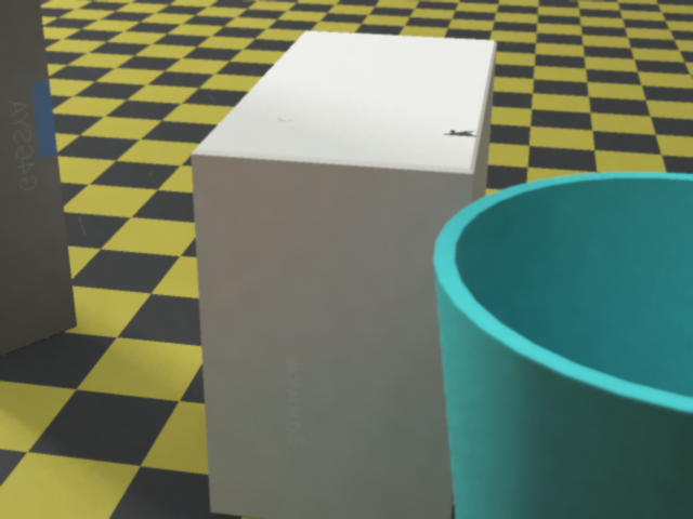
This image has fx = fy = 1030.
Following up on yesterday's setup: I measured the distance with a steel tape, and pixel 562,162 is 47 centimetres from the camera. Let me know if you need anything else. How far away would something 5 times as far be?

235 centimetres.

